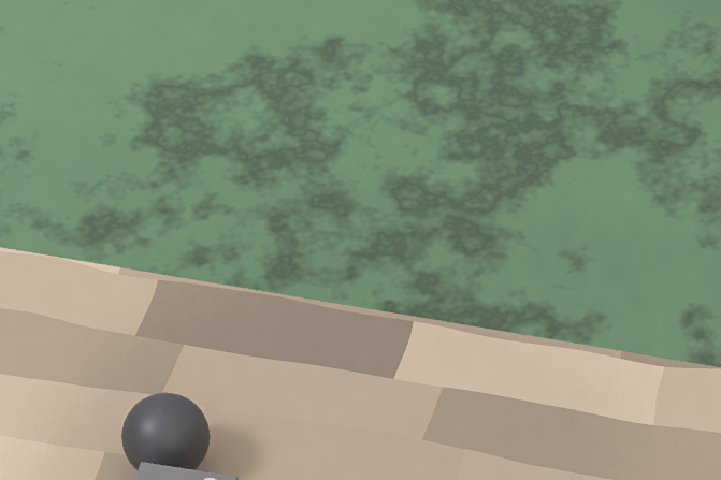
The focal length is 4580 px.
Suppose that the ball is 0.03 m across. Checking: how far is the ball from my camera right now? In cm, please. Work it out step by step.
Actual size ≈ 3.0 cm (from the question)
Opposite edges: (123, 431), (208, 431)
Apparent size = 208 - 123 = 85 px
Depth = focal length · actual size / apparent size = 4580 · 3.0 / 85 = 161.6 cm
